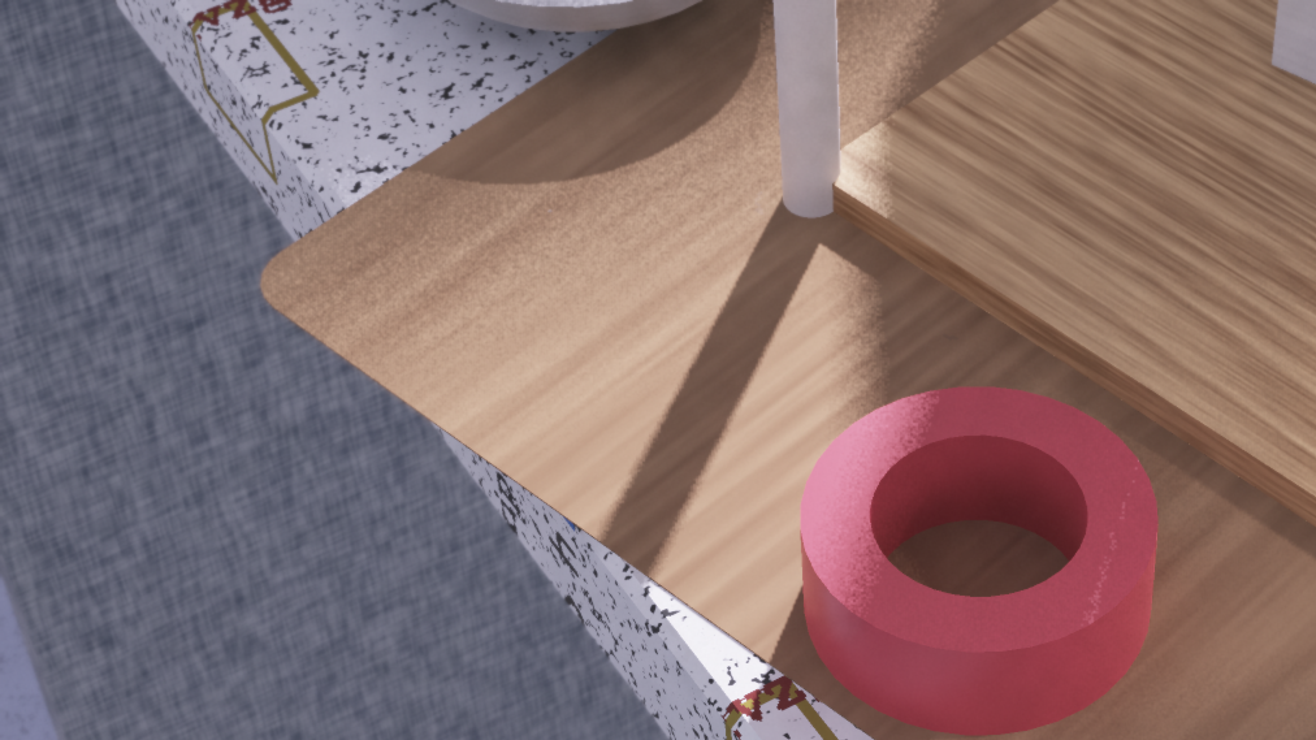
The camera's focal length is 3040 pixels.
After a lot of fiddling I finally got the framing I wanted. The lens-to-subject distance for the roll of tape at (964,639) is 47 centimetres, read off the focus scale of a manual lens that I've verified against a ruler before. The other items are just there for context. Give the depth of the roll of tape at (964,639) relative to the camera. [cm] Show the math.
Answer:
Depth ~ 47.0 cm, as given
No estimate is needed, so the answer is 47.0 cm.
